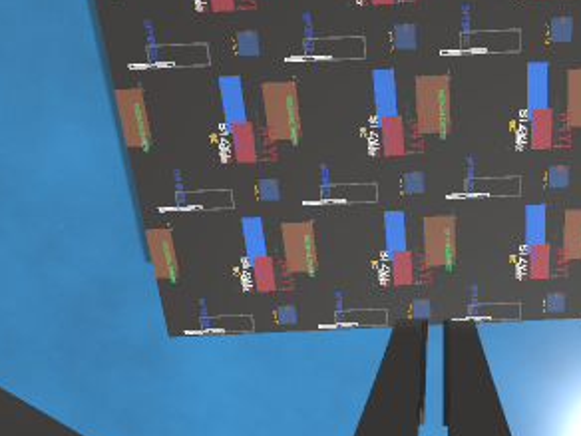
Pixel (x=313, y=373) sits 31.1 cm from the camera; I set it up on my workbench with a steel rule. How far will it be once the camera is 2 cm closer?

29.1 cm

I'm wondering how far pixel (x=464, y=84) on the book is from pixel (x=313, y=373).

14.5 cm

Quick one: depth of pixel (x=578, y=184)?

23.5 cm

